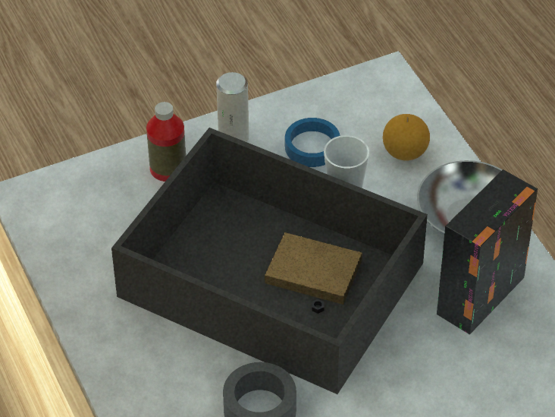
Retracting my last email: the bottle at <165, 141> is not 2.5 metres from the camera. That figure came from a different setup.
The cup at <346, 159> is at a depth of 2.98 metres.
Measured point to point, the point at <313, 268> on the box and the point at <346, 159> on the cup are 0.22 metres apart.
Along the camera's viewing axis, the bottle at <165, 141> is 2.96 metres out.
